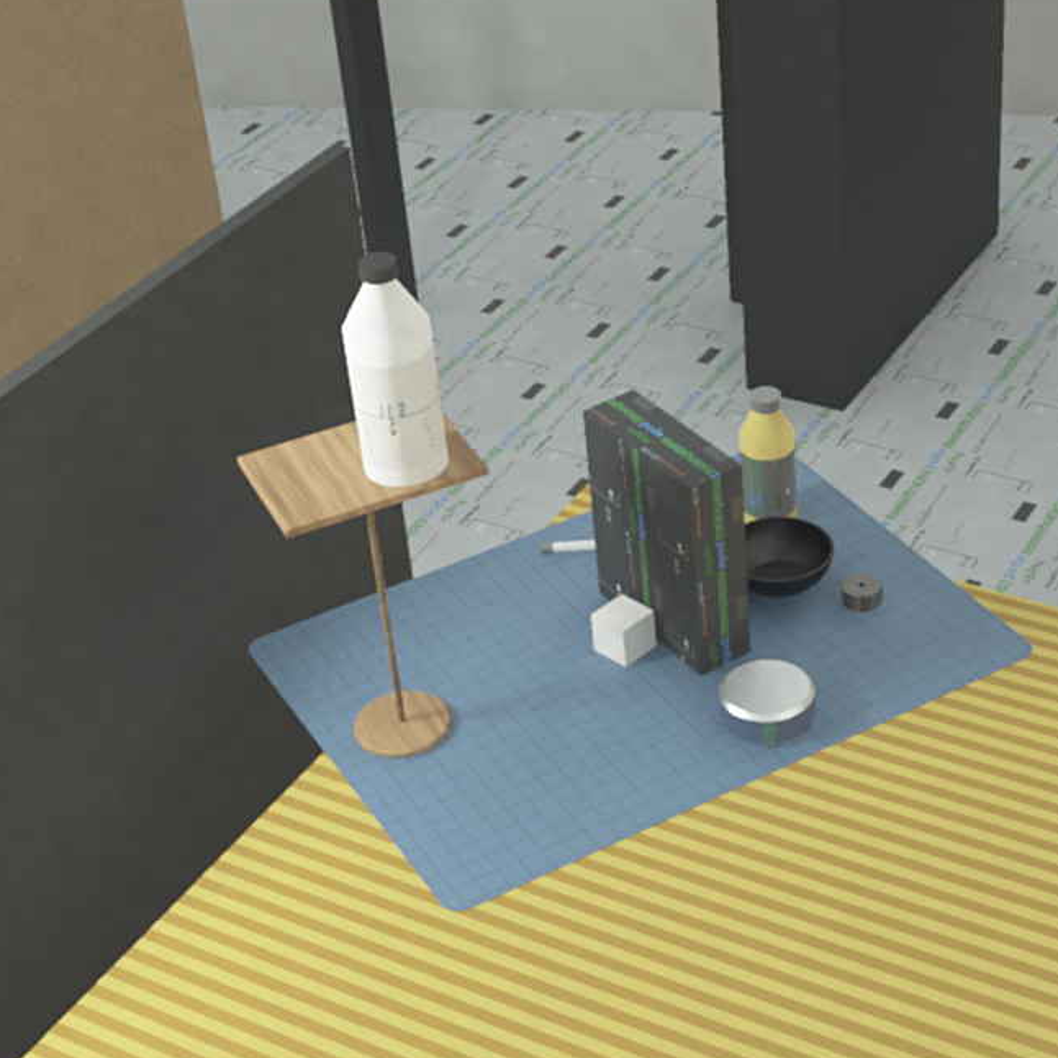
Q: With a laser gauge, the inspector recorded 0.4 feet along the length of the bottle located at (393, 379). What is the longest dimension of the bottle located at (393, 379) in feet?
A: 0.4 feet
